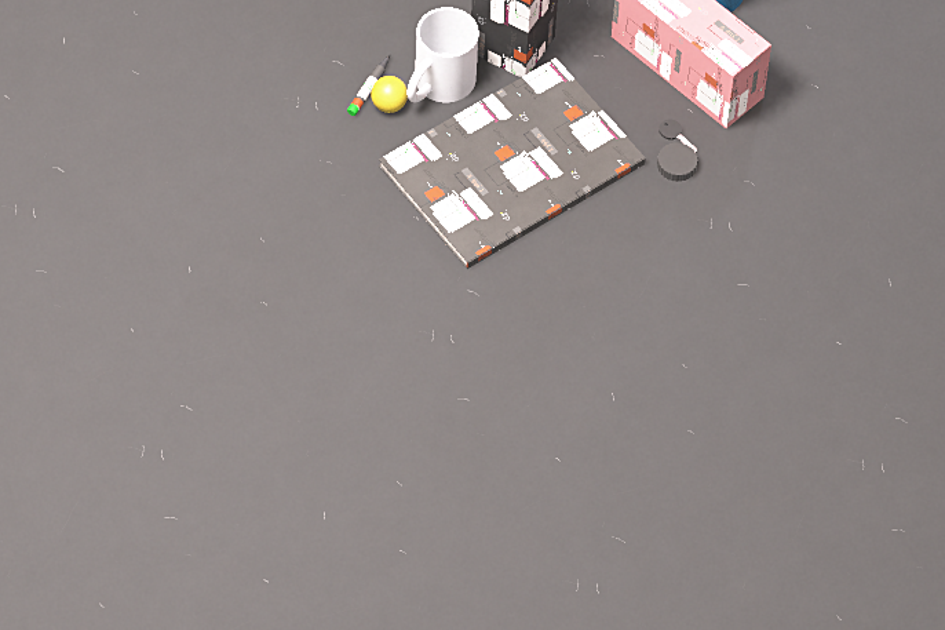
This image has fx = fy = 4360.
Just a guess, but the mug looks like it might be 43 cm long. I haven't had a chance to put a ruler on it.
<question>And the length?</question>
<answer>Approximately 10 cm.</answer>
